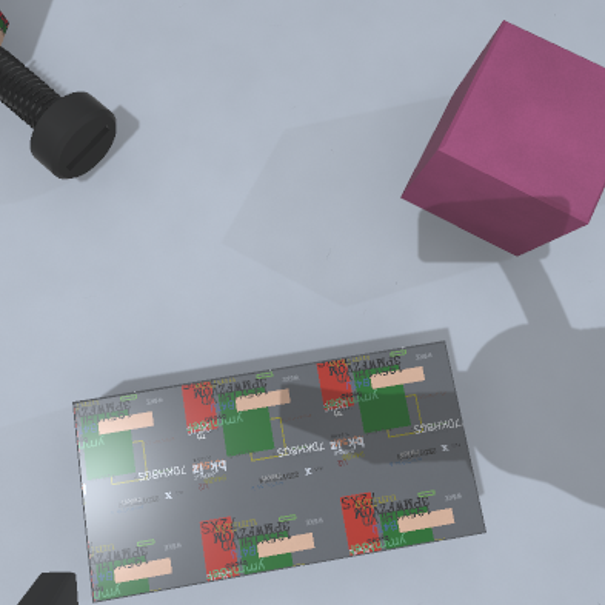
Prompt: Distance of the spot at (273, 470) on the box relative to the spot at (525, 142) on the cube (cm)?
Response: 15.4

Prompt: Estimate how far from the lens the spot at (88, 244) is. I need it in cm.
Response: 25.4

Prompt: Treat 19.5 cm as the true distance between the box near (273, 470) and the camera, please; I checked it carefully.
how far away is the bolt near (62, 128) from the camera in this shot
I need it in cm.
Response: 20.3

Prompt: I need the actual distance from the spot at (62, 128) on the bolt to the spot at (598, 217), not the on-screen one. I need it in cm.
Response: 22.6

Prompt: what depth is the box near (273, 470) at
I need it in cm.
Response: 19.5

